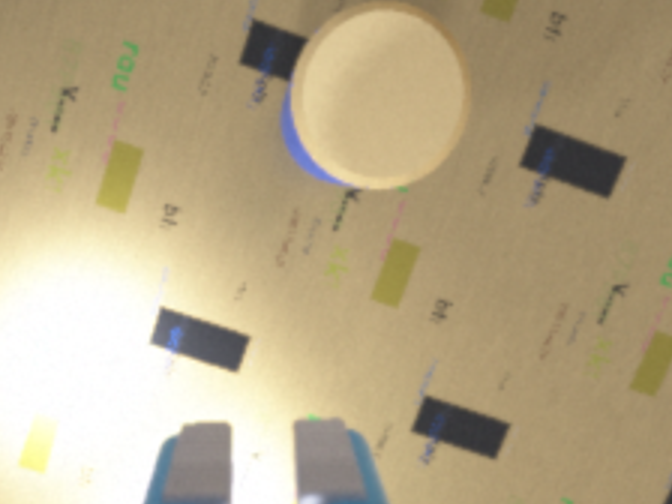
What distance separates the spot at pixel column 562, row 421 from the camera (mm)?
432 mm.
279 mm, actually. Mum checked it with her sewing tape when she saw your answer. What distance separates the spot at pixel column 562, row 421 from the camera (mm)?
279 mm.
